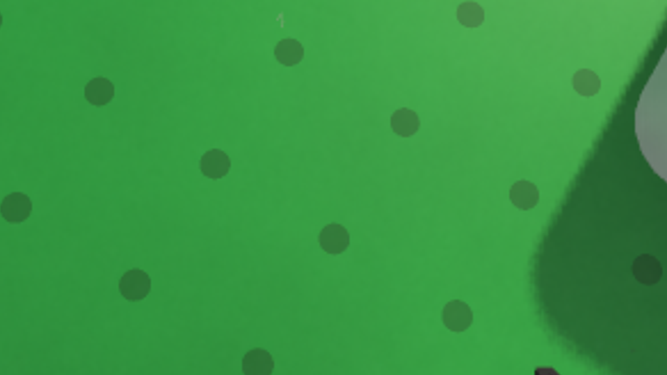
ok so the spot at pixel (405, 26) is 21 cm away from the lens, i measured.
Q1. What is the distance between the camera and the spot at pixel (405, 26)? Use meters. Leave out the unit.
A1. 0.21

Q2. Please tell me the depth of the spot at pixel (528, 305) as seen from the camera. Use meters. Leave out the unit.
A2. 0.201

